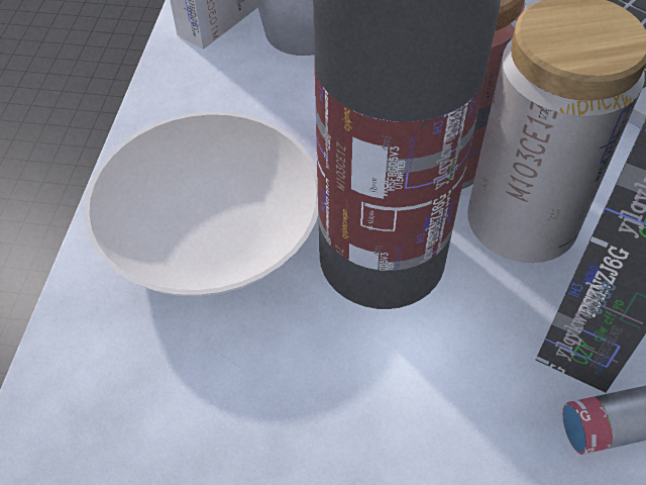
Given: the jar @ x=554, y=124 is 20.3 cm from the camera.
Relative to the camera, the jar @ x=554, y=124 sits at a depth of 20.3 cm.
